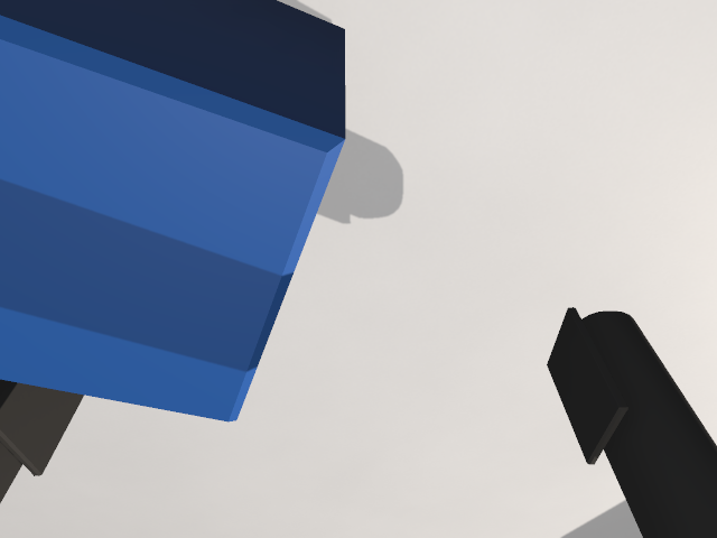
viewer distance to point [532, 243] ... 4.5 in
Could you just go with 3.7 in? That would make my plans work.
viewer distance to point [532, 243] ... 4.5 in
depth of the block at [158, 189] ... 1.8 in
